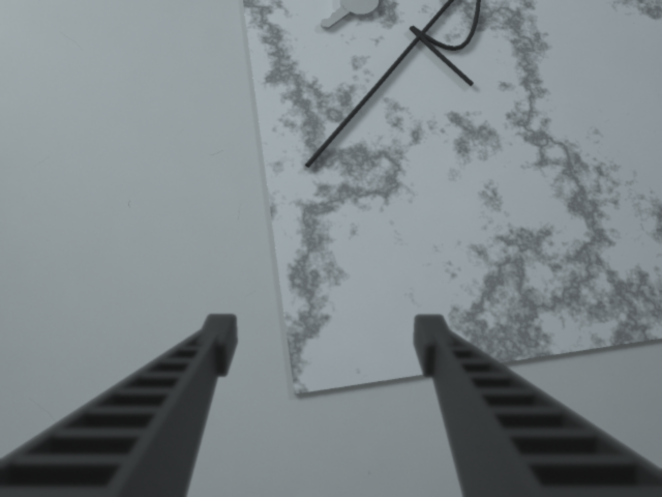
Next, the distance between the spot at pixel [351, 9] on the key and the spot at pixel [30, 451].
Approx. 362 millimeters.
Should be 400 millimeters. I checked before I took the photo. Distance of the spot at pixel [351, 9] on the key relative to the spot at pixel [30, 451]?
400 millimeters.
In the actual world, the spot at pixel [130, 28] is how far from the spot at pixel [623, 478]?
Approx. 417 millimeters.
